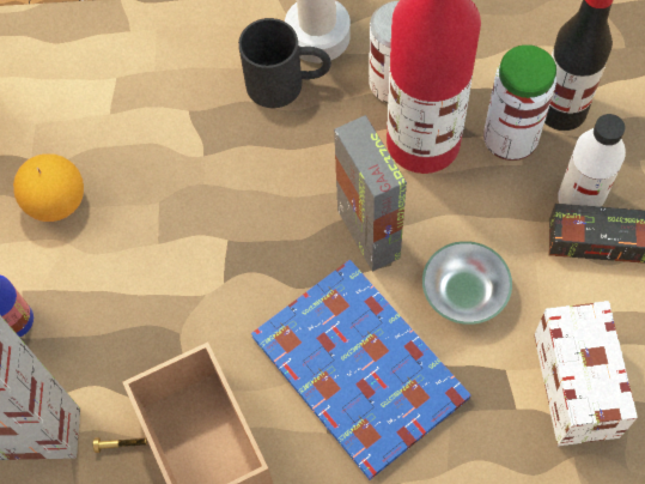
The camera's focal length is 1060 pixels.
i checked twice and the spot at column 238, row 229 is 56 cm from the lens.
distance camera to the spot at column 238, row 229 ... 56 cm
